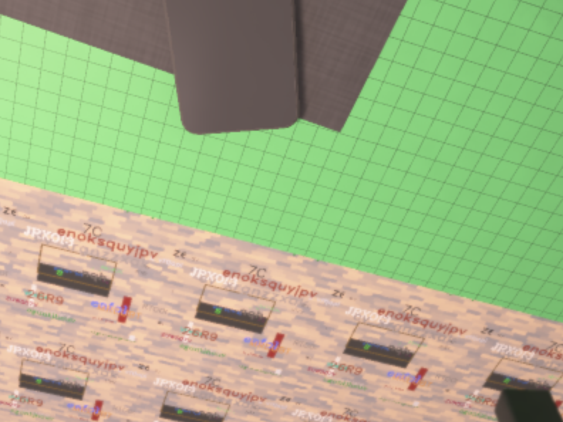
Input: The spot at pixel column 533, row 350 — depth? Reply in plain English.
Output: About 146.9 cm.
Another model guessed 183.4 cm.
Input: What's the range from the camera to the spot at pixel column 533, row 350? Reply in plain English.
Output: Estimated at 146.9 cm.
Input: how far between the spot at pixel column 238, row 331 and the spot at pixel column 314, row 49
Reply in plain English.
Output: Estimated: 110.5 cm.
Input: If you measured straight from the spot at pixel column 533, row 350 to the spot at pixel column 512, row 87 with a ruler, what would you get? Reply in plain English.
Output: 121 cm or so.
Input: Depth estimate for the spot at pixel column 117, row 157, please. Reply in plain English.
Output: 41.1 cm, roughly.
